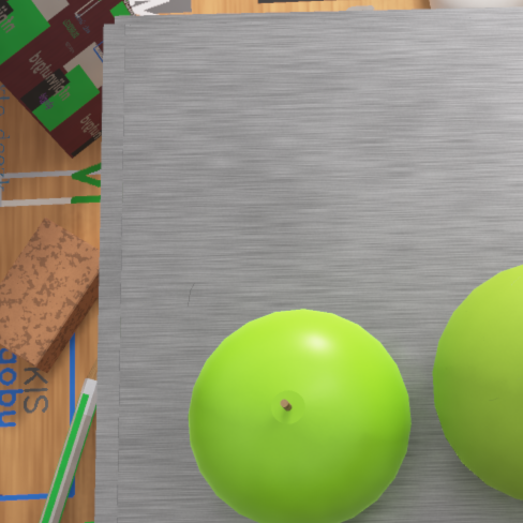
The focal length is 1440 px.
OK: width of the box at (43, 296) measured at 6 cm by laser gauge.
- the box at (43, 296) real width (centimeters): 6
